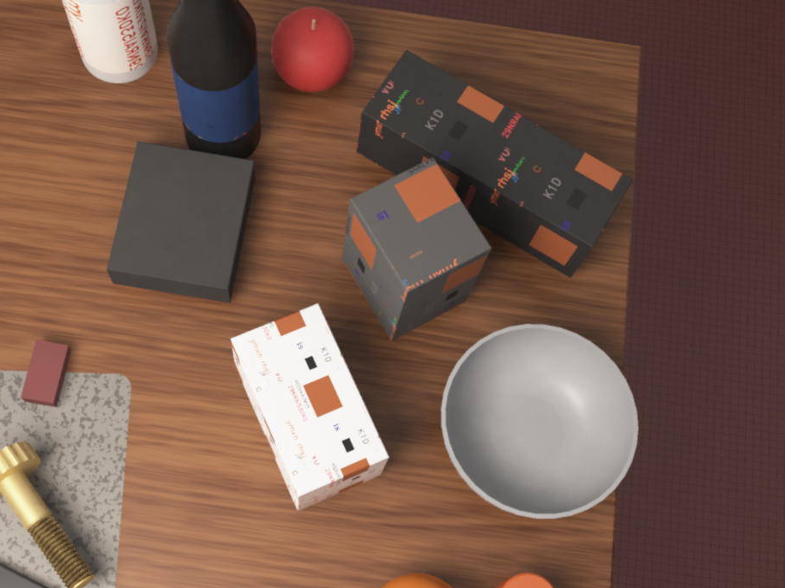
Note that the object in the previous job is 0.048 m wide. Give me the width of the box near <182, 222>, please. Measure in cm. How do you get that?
Distance from the camera ≈ 79.2 cm
Opposite edges: (121, 209), (244, 234)
Span in pixels = √((244 − 121)² + (234 − 209)²) = 126 px
Focal length ≈ 1080 px
Real span = distance from the camera × span in pixels / focal length = 79.2 × 126 / 1080 = 9.2 cm
